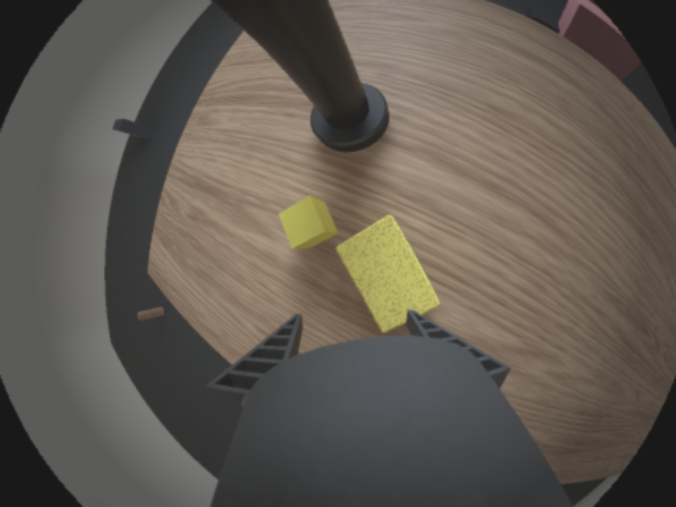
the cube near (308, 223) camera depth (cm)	20.7
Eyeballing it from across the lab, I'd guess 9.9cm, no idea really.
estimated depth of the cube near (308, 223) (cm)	20.7
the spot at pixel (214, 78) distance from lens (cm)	31.1
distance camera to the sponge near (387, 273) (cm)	18.4
